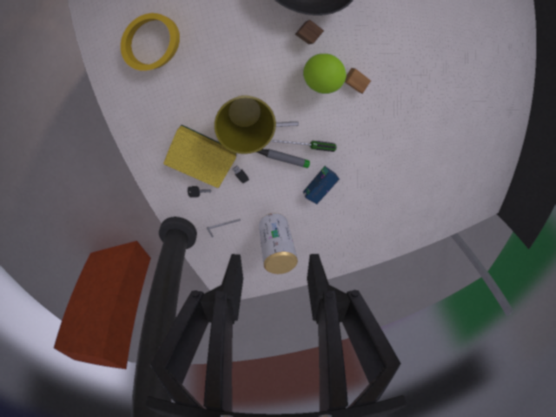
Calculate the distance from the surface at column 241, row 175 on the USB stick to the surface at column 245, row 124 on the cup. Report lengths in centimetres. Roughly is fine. The distance is about 10 cm.
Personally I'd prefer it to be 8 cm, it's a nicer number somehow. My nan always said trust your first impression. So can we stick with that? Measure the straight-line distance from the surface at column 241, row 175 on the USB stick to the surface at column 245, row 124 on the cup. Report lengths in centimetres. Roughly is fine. My estimate is 10 cm.
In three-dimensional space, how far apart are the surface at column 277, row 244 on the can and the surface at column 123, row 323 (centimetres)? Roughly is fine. Estimated: 147 cm.
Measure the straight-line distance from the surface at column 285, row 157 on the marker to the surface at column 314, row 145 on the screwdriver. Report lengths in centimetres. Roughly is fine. About 6 cm.
